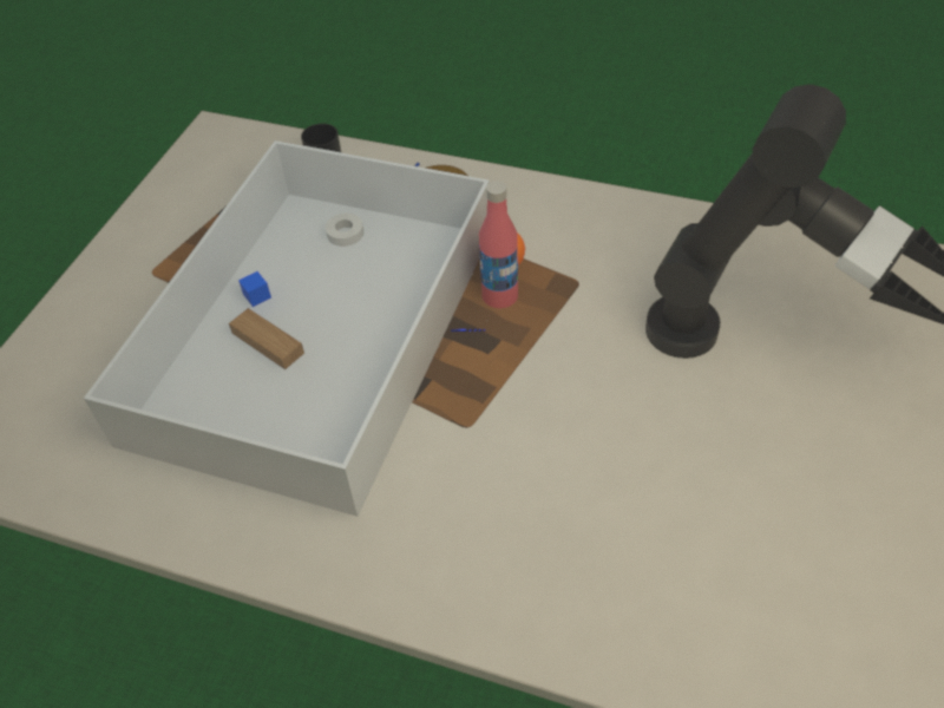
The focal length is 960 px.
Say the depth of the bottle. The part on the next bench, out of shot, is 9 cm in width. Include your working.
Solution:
Real size ≈ 5.8 cm
Opposite edges: (479, 244), (517, 244)
Apparent size = 517 - 479 = 38 px
Distance = focal length · real size / apparent size = 960 · 5.8 / 38 = 146.5 cm
